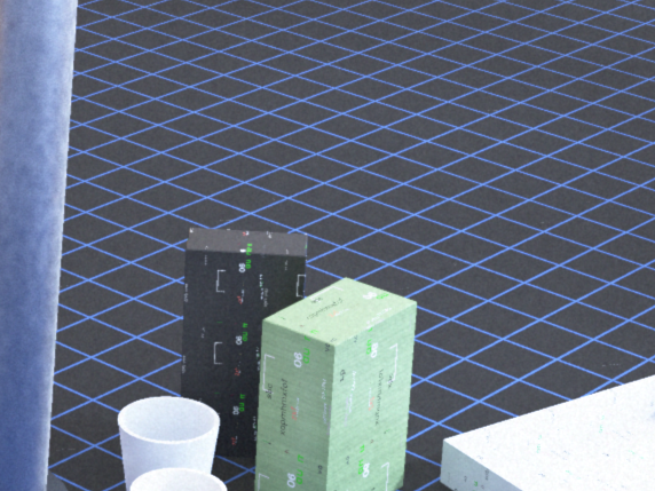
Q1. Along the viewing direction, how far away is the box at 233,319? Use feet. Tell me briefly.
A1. Looks like 6.1 feet.

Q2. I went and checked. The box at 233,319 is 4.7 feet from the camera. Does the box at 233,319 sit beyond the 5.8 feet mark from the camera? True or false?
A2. False

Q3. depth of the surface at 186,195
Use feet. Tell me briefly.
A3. 6 feet from the camera.

